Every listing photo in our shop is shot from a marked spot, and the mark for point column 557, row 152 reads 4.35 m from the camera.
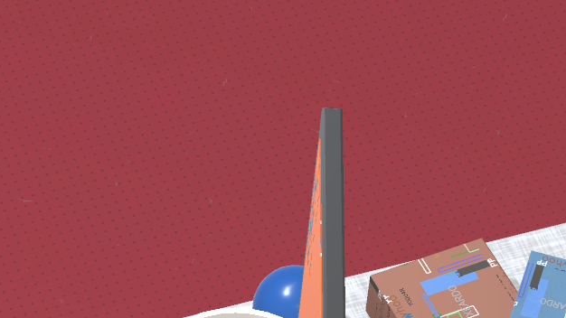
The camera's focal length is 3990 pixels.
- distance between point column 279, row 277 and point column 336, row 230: 0.63 m
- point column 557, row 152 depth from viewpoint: 4.35 m
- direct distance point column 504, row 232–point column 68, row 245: 0.47 m
